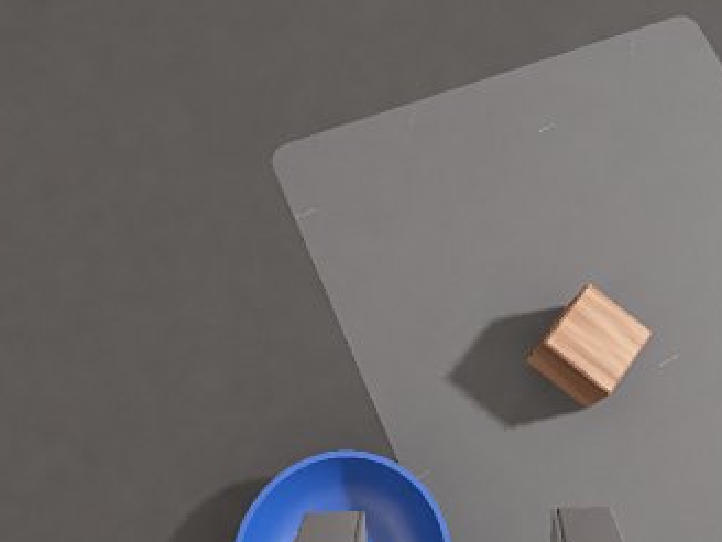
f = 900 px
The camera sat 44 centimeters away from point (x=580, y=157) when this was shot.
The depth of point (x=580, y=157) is 44 centimeters.
